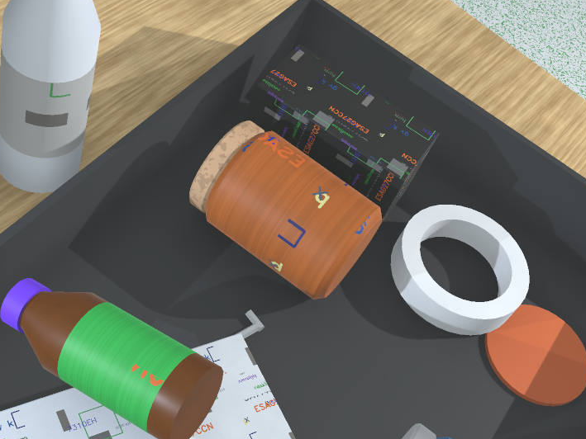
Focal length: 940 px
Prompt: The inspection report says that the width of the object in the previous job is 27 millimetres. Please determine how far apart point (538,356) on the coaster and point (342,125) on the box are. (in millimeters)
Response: About 230 millimetres.

